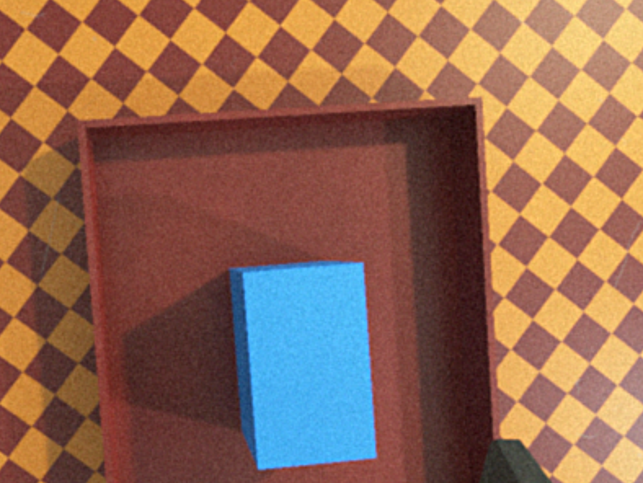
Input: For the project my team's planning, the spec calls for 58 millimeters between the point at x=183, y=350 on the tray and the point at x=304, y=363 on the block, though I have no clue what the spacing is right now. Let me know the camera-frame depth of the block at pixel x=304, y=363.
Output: 250 millimeters
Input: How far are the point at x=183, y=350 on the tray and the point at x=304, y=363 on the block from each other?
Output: 67 millimeters
